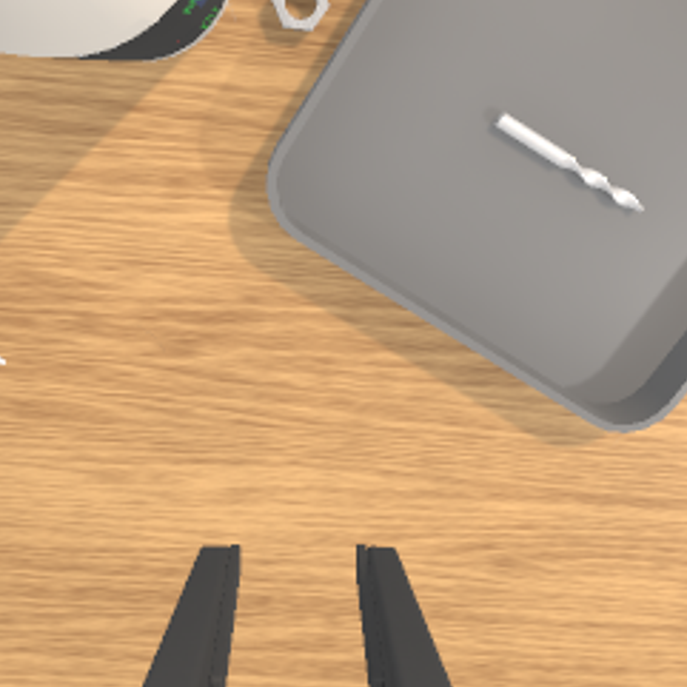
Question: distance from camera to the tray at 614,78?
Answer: approximately 0.276 metres

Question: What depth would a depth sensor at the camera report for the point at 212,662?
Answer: approximately 0.093 metres

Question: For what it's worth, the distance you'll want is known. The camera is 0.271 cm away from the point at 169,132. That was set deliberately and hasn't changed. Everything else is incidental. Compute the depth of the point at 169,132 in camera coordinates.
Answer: I think there's been a mix-up: it looks like 0.271 metres, not 0.271 cm.

